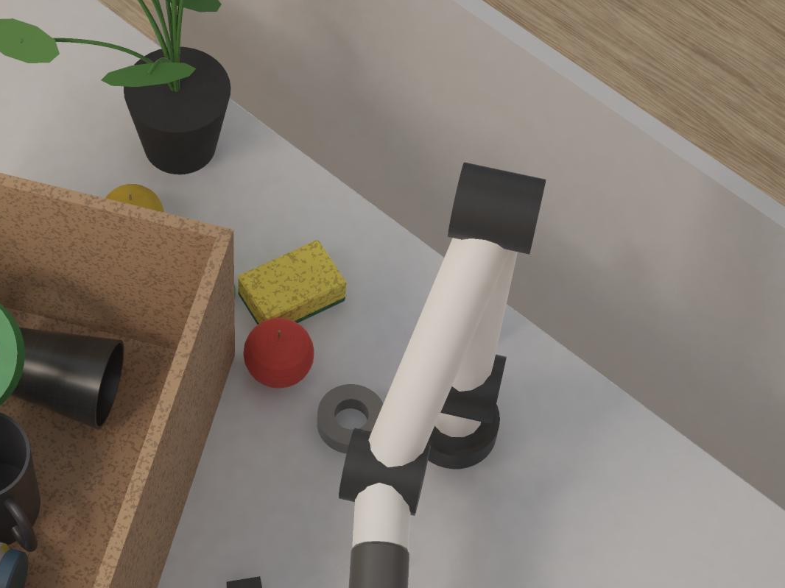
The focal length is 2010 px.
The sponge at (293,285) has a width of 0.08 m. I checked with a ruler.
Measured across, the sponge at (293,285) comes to 0.08 m.
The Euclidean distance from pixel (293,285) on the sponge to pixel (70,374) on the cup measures 0.3 m.
